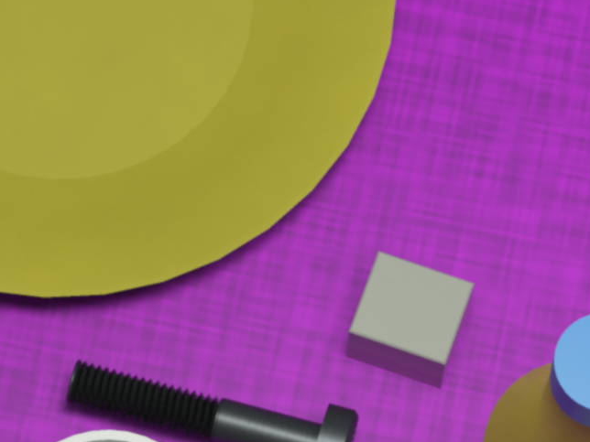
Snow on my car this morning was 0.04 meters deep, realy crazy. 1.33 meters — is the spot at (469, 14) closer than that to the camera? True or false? False
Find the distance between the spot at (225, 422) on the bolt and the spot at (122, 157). I get 0.11 meters.
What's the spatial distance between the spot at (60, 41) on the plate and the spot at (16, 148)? Close to 0.04 meters.
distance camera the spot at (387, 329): Roughly 1.54 meters from the viewpoint.
